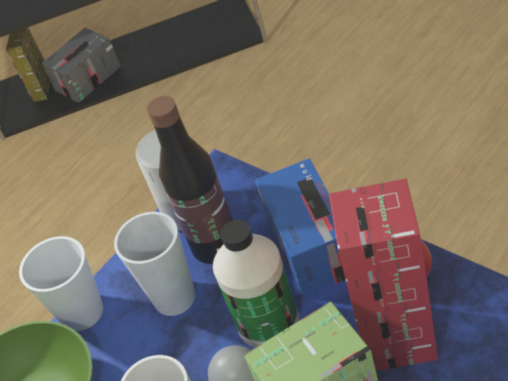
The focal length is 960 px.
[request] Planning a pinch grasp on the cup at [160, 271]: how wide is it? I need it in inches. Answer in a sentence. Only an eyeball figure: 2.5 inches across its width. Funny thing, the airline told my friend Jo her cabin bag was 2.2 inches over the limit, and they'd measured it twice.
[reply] It measures about 2.4 inches.
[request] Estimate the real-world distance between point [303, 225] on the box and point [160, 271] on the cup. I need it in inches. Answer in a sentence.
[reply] My estimate is 6.4 inches.
